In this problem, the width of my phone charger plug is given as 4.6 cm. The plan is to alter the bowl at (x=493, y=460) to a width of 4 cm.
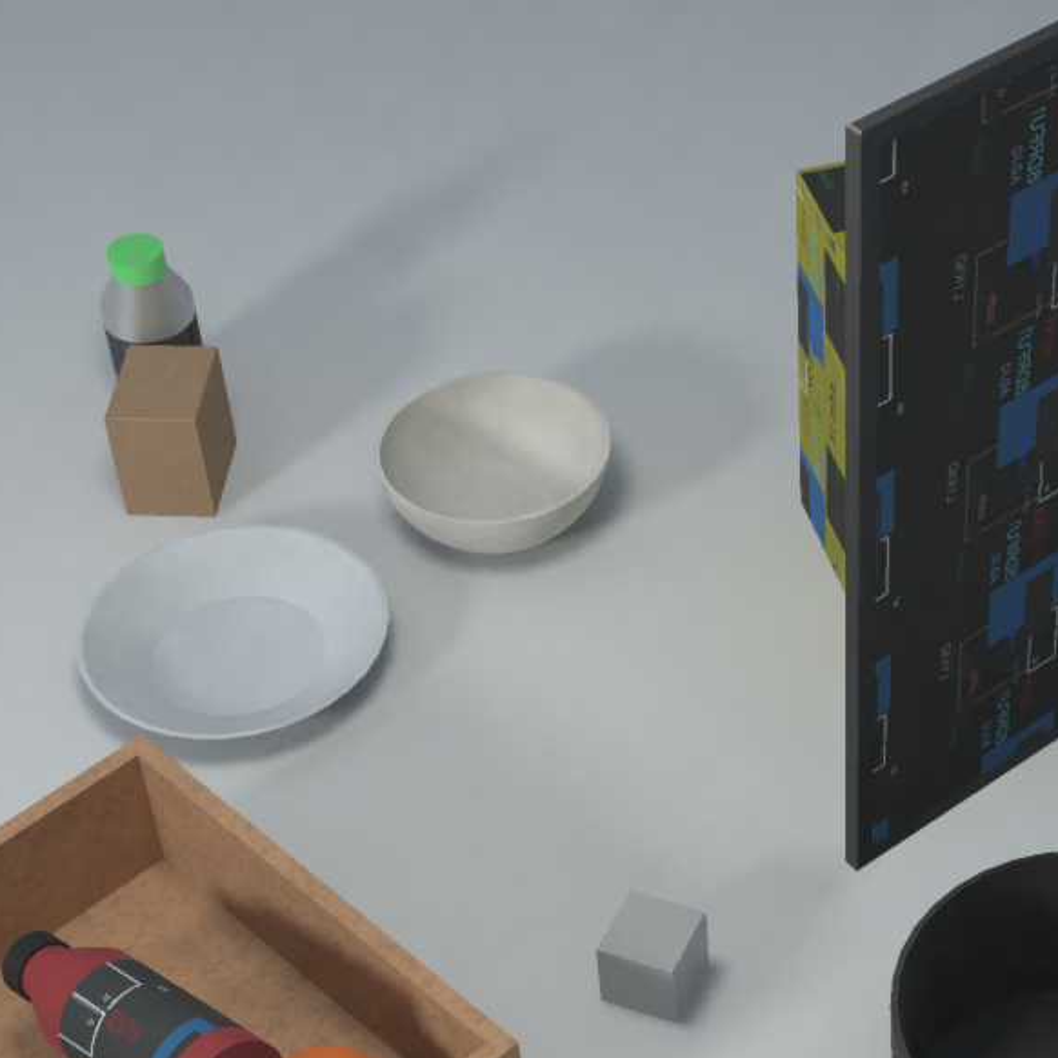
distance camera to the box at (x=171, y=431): 147 cm.
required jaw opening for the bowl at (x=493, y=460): 12 cm.
